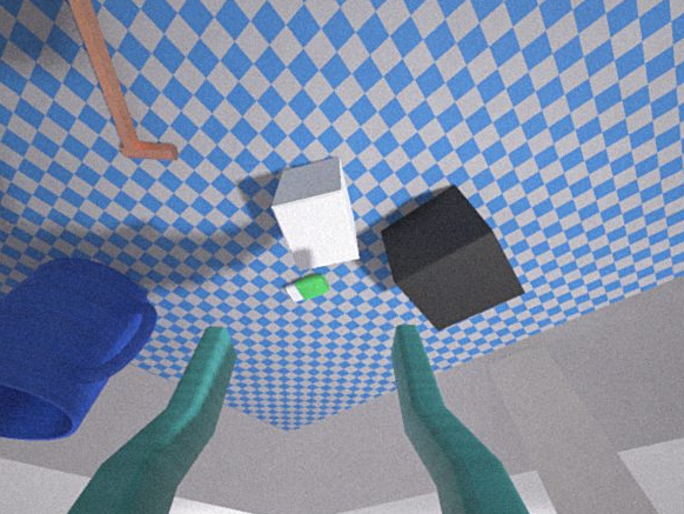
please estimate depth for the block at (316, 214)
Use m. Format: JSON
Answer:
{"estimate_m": 0.155}
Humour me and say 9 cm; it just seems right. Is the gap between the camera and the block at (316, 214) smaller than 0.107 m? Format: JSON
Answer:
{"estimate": false}
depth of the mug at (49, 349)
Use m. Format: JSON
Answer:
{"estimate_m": 0.178}
